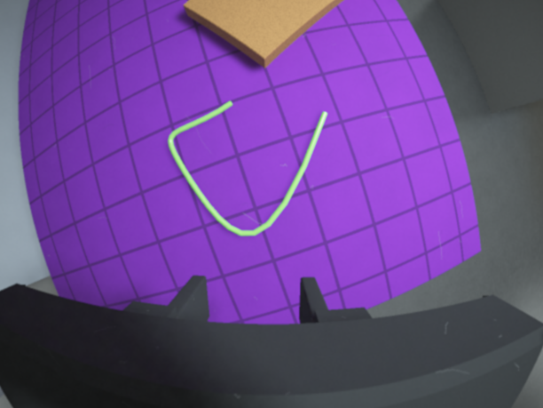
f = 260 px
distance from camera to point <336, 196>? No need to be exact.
Approx. 0.24 meters
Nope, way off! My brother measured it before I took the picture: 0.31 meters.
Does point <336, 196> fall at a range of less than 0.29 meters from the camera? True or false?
False
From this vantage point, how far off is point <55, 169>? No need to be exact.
Approx. 0.31 meters
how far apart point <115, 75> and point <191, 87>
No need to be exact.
Approx. 0.13 meters
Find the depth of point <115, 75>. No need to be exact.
Approx. 0.3 meters
